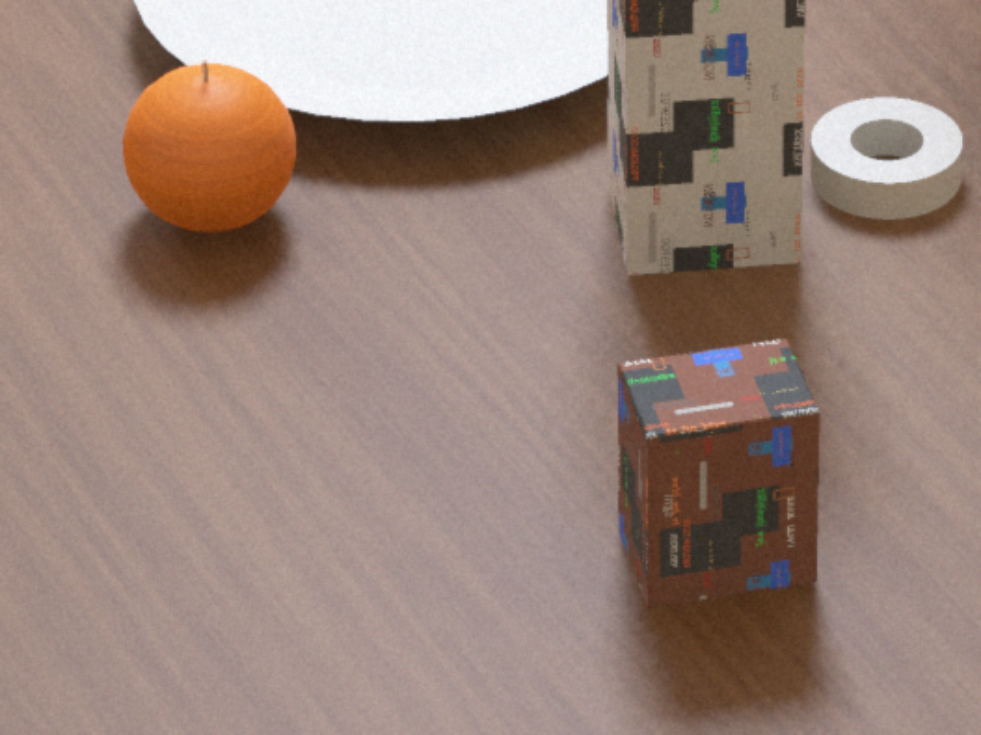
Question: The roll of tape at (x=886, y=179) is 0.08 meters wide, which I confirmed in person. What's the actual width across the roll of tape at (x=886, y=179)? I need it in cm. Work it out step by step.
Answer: Physical span ~ 8.0 cm (your figure)
Answer: 8.0 cm
